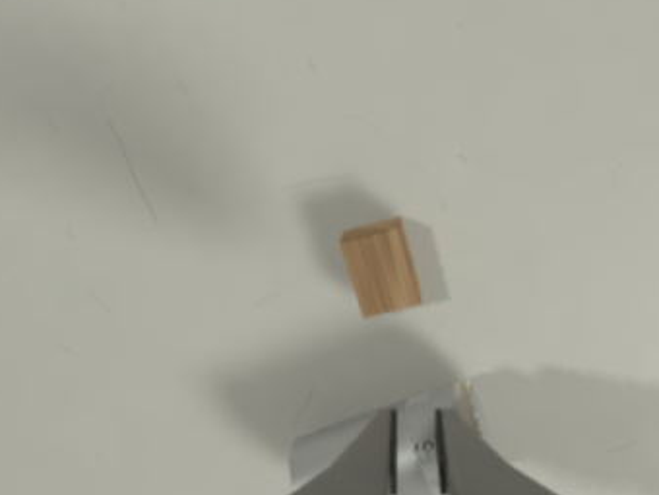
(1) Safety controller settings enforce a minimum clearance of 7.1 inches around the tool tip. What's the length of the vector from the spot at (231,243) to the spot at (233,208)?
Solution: About 0.4 inches, straight-line.
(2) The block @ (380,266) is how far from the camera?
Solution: Around 6.9 inches.
